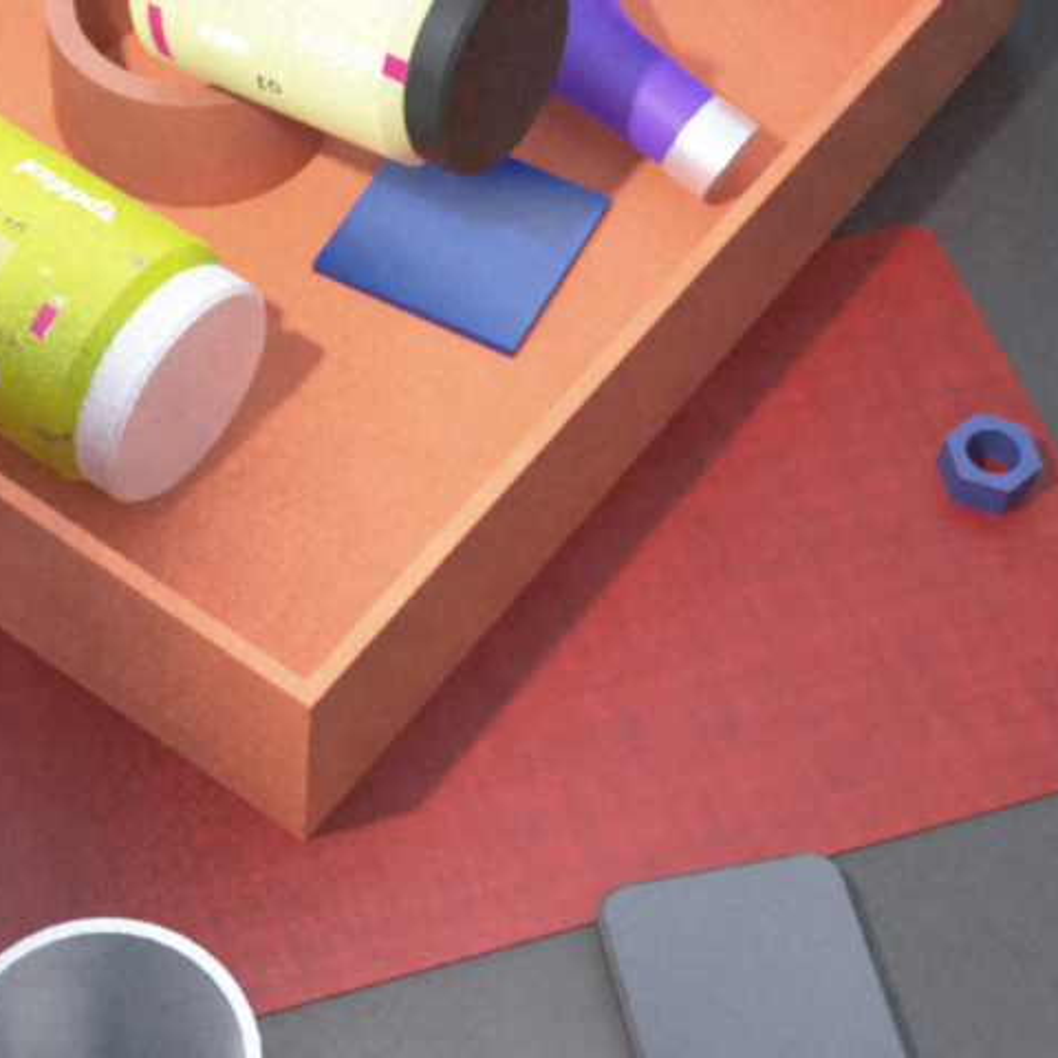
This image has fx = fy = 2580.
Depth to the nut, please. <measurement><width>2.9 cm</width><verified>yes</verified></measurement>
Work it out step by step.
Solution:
Real size = 2.9 cm (given)
Edges: (939, 450), (1035, 477)
Size in the image = sqrt((1035 - 939)**2 + (477 - 450)**2) = 100 px
Distance = focal length * real size / size in the image = 2580 * 2.9 / 100 = 74.8 cm
